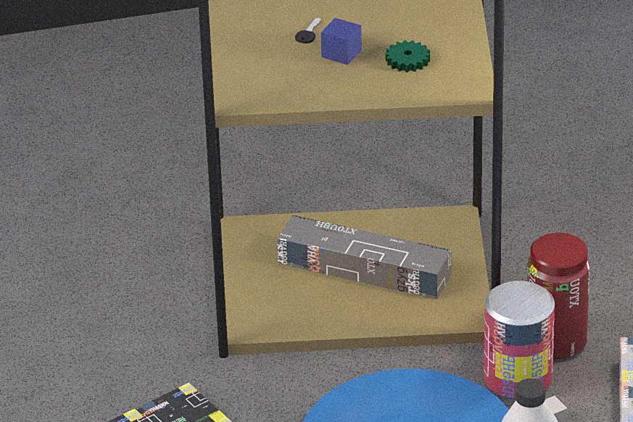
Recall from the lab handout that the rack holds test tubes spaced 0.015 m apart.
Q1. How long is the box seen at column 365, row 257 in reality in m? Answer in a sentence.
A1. The span of the box seen at column 365, row 257 along its longest direction is 0.2 m.

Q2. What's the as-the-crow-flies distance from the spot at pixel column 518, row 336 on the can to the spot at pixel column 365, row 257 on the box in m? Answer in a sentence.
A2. The 3D distance between the spot at pixel column 518, row 336 on the can and the spot at pixel column 365, row 257 on the box comes to 0.25 m.

